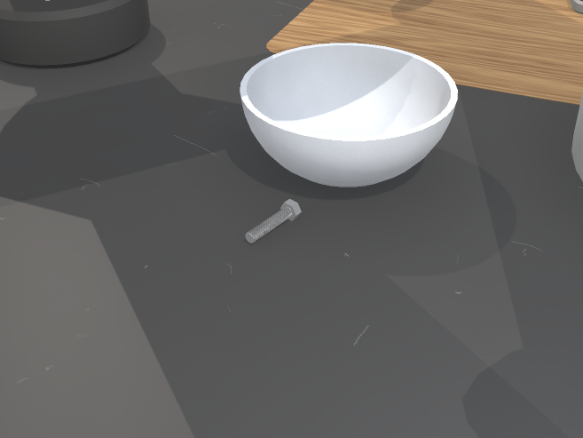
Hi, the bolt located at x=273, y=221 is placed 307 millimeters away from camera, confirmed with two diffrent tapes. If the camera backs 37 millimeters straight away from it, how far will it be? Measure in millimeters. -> That comes to 344 millimeters.
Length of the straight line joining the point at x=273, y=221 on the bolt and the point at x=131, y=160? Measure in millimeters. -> I get 88 millimeters.
